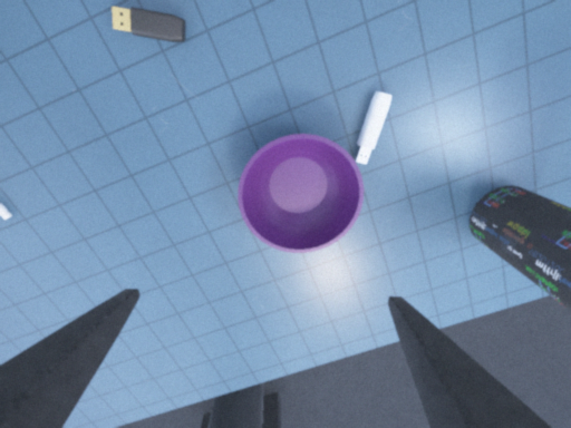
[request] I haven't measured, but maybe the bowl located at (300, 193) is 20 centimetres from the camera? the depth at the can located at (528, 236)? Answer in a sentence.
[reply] Relative to the camera, the can located at (528, 236) sits at a depth of 19.6 centimetres.
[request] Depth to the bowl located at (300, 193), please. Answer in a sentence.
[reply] In camera coordinates, the bowl located at (300, 193) has a depth of 24.1 centimetres.
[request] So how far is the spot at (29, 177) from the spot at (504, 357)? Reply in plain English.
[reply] Straight-line distance, the spot at (29, 177) to the spot at (504, 357): 208.8 centimetres.
